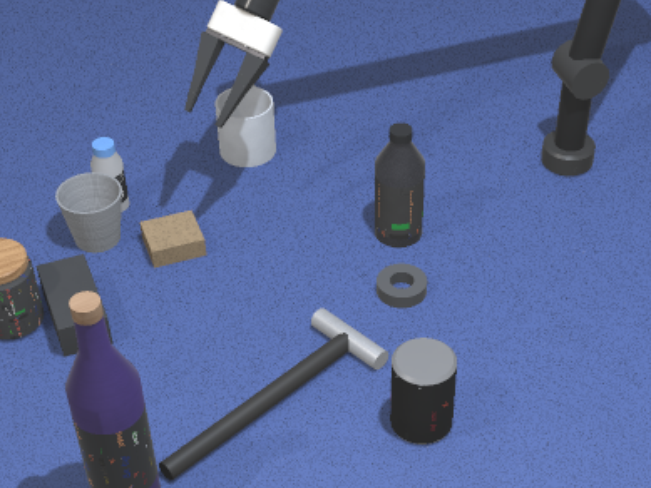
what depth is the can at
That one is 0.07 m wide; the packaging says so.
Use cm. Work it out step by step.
Physical span ≈ 7.0 cm (your figure)
Opposite edges: (392, 389), (454, 392)
Apparent span = √((454 - 392)² + (392 - 389)²) = 62 px
Focal length ≈ 1270 px
Depth = focal length × physical span / apparent span = 1270 × 7.0 / 62 = 143.4 cm
